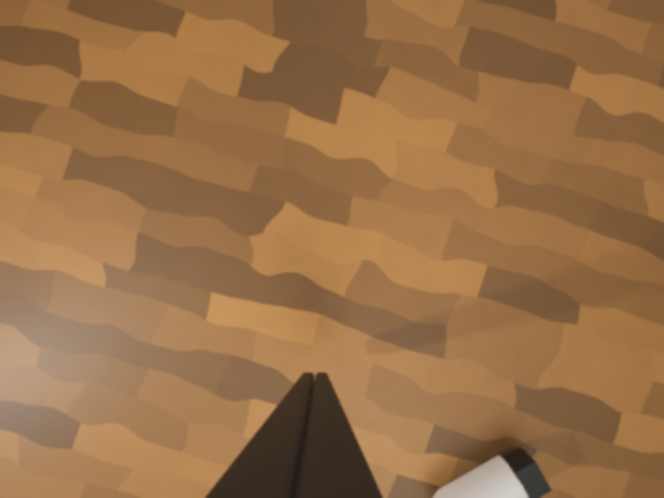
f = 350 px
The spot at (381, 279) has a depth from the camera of 6.6 in.
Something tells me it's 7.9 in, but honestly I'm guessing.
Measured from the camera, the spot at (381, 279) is 6.6 in away.
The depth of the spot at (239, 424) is 6.6 in.
